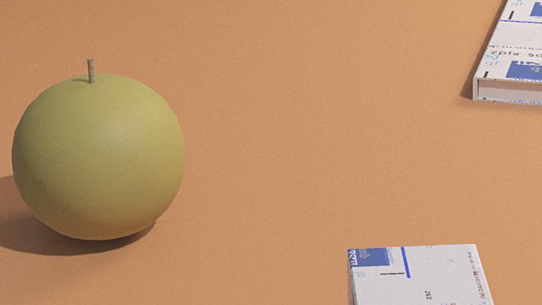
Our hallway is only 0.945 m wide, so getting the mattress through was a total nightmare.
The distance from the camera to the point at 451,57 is 0.798 m.
